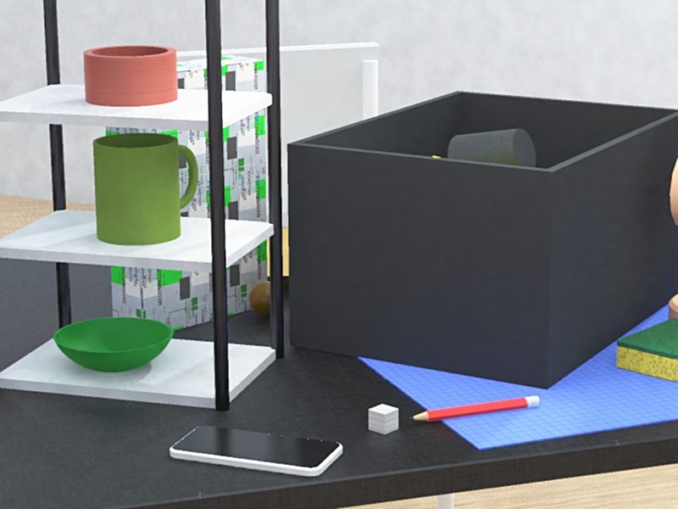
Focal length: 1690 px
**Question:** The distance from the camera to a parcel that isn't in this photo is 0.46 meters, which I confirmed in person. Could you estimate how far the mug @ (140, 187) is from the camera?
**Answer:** 1.65 meters

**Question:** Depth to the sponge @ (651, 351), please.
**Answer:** 1.71 meters

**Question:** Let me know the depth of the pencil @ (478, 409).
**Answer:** 1.6 meters

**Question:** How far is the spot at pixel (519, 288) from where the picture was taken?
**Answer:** 1.67 meters

